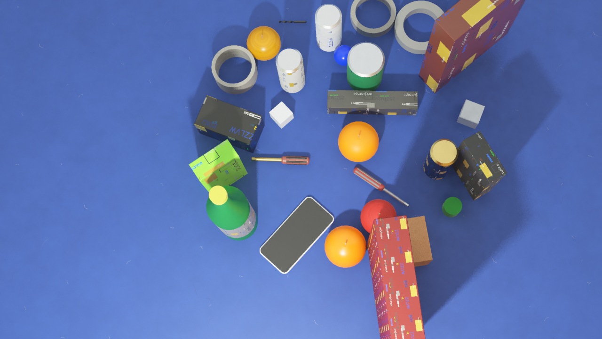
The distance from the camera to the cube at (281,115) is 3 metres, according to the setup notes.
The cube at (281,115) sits 3 metres from the camera.
